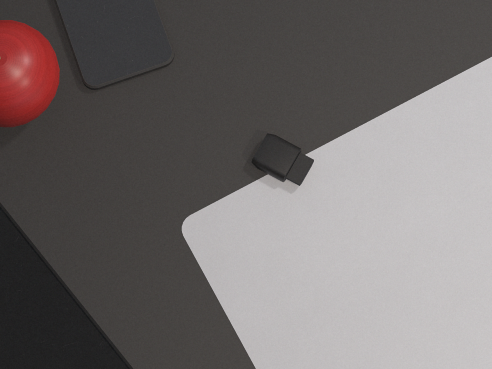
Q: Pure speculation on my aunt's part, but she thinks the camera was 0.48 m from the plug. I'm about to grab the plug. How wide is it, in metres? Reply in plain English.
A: roughly 0.03 m
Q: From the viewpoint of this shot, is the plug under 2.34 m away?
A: Yes
